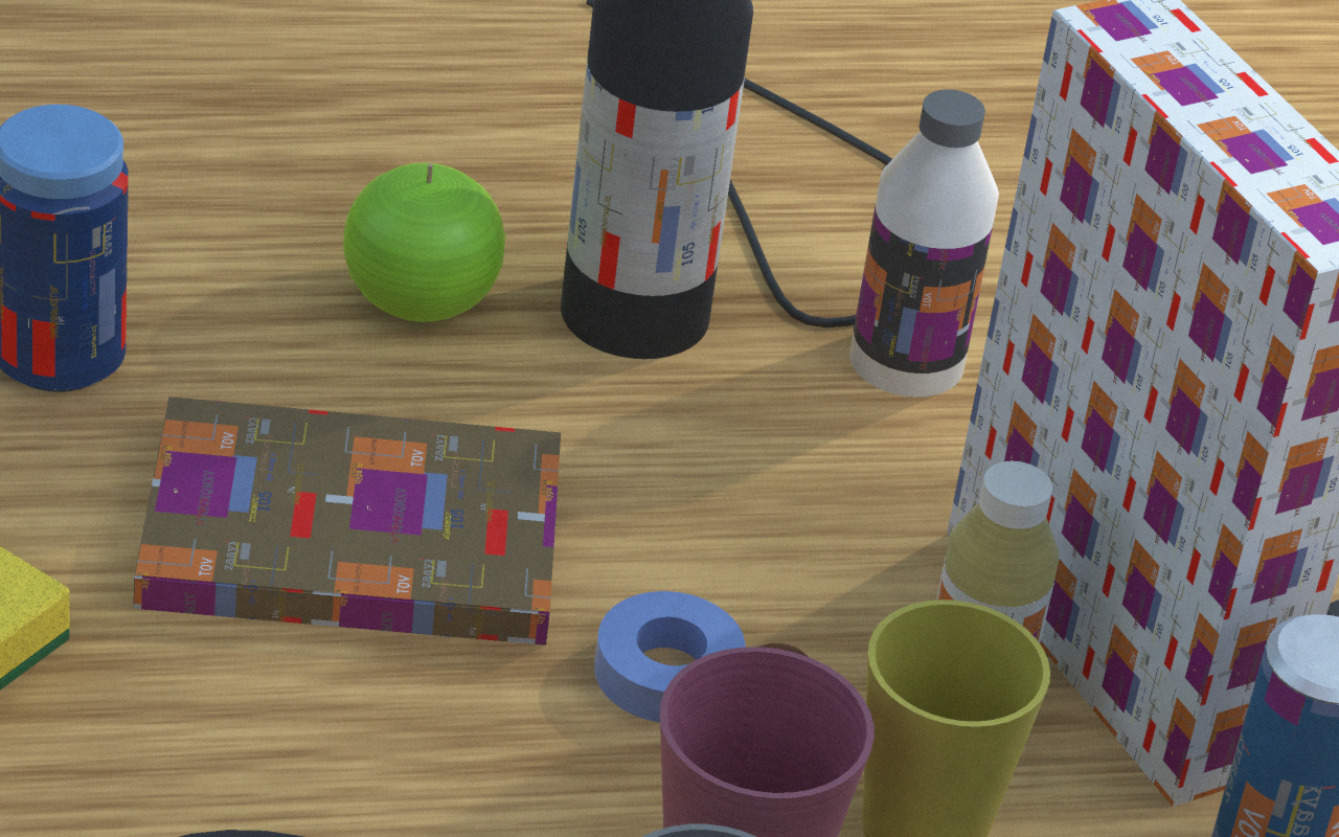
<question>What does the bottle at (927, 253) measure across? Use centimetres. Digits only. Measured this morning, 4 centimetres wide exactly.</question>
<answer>4</answer>
